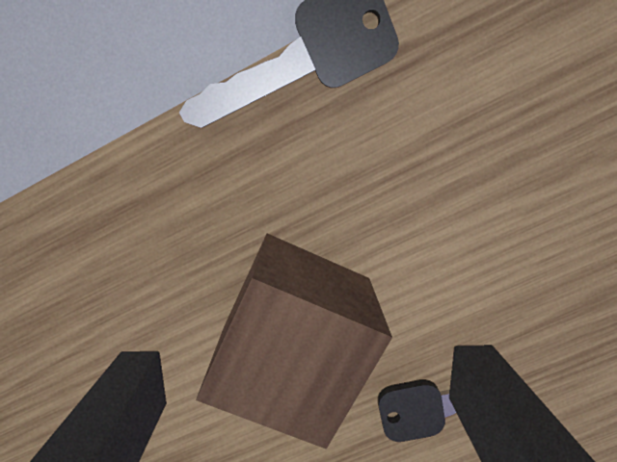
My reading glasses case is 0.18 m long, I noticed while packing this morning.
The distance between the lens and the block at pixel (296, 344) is 0.082 m.
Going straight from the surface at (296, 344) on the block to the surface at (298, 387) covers 0.01 m.
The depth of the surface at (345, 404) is 0.086 m.
